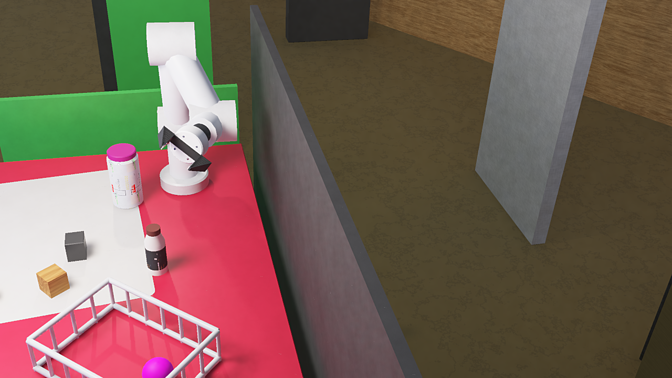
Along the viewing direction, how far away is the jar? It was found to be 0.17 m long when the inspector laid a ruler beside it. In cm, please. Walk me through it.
True size = 17.0 cm (given)
Edge pixels: (120, 143), (129, 208)
Size in the image = √((129 - 120)² + (208 - 143)²) = 66 px
Focal length ≈ 720 px
Depth = focal length · true size / size in the image = 720 · 17.0 / 66 = 185.5 cm
